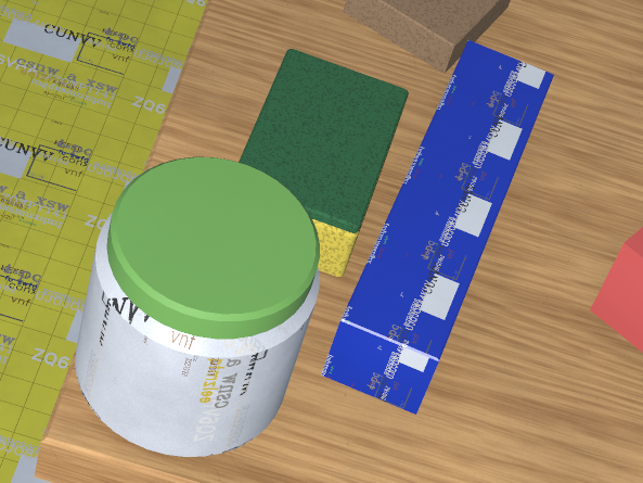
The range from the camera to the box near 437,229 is 87.2 cm.
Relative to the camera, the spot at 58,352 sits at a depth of 197.3 cm.
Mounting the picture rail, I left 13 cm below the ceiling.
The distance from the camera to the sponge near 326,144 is 89.4 cm.
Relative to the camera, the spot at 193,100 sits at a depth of 94.7 cm.
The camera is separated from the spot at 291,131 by 89.5 cm.
